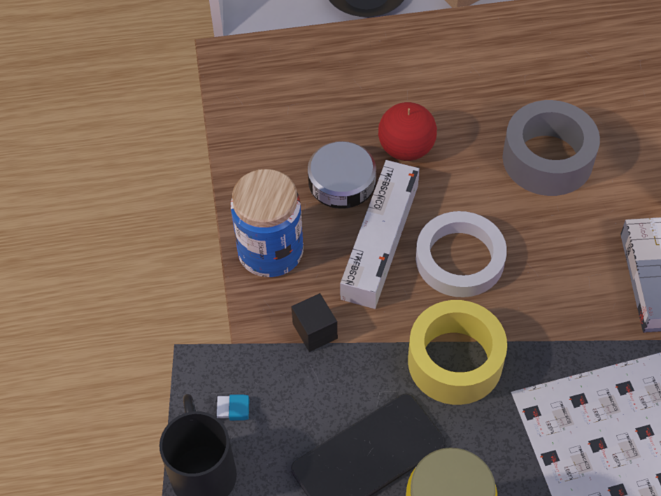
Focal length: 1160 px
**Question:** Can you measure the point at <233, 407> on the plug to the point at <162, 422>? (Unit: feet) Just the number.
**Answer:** 3.2

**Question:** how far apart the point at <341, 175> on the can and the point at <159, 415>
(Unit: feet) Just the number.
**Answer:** 3.2

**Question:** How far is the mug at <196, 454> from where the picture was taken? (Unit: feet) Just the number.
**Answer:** 4.2

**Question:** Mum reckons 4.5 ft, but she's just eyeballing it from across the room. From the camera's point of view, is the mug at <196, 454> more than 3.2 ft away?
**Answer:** yes

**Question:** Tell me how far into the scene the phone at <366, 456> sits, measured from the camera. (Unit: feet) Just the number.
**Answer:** 4.1

